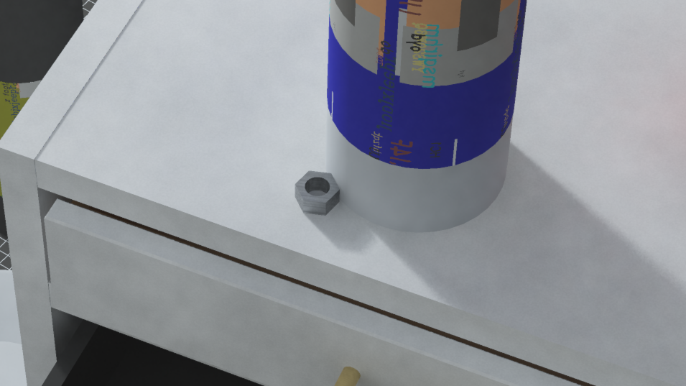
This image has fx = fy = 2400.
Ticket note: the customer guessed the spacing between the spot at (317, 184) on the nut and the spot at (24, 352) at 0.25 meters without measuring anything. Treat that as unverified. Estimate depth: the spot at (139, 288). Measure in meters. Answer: 1.016
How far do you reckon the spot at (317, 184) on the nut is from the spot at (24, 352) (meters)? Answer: 0.202
